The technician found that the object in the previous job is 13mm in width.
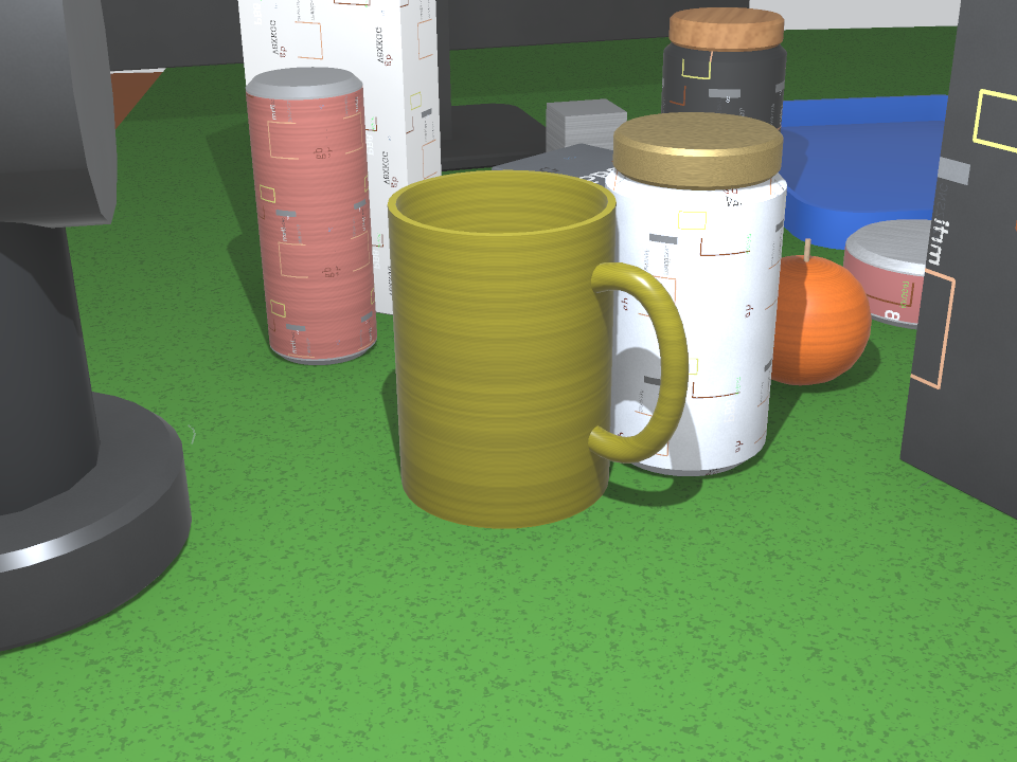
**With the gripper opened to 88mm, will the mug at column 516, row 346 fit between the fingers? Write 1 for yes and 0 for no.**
0

